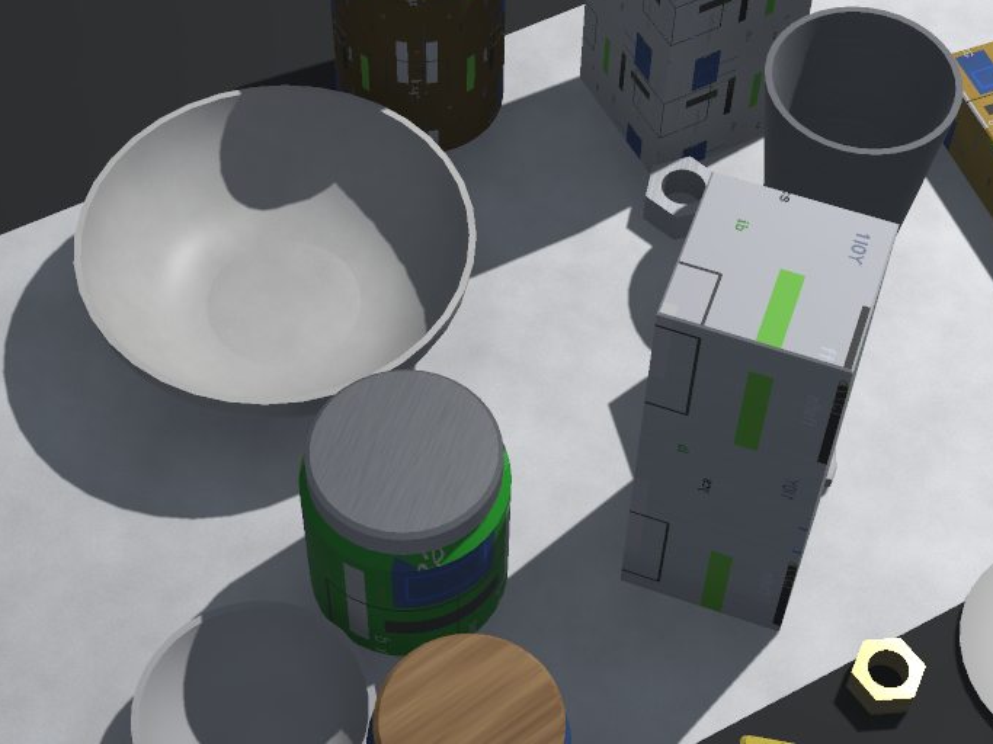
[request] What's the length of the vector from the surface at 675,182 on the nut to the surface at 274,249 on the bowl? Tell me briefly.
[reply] Around 188 millimetres.
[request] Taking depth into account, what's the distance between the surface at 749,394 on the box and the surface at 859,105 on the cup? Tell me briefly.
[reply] About 257 millimetres, straight-line.
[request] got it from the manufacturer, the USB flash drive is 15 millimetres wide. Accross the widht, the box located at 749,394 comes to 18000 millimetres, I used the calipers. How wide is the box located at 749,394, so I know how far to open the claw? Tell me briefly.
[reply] I think there's been a mix-up: it looks like 68 millimetres, not 18000 millimetres.
